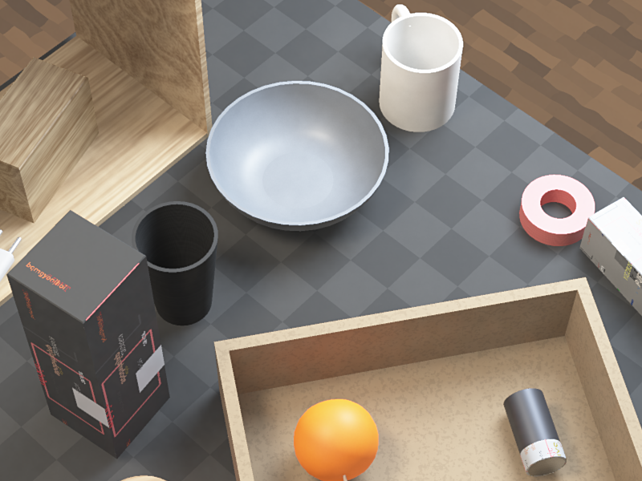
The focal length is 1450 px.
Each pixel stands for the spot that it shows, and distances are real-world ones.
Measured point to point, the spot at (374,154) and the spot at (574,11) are 46 in apart.
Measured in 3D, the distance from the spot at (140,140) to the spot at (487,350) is 15 in.
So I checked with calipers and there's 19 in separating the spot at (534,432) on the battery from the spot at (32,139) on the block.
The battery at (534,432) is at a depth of 44 in.
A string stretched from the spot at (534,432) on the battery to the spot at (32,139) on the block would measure 19 in.
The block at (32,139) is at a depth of 48 in.
